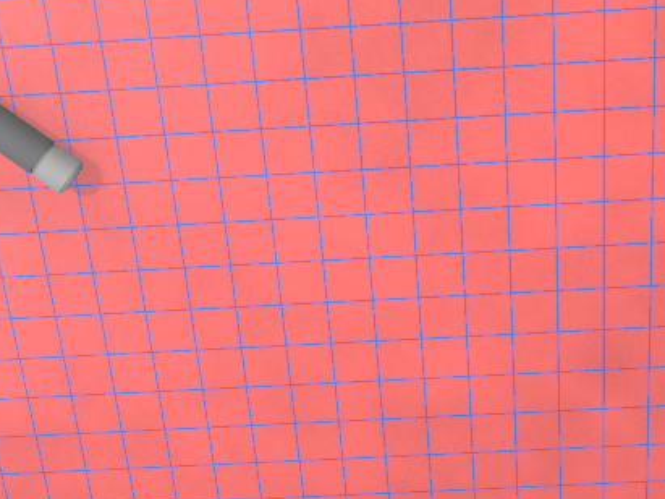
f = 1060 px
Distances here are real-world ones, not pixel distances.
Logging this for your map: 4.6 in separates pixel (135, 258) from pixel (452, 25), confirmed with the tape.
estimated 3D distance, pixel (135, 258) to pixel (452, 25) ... 4.6 in
